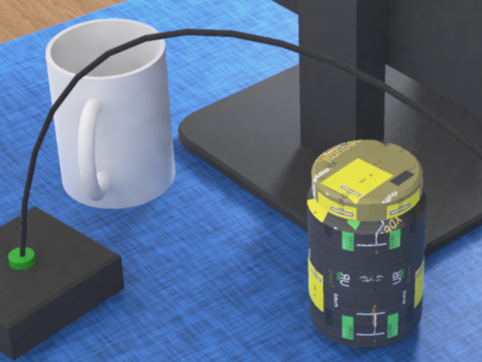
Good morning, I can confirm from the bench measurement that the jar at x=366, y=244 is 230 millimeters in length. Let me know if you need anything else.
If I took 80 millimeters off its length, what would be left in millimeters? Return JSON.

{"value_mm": 150}

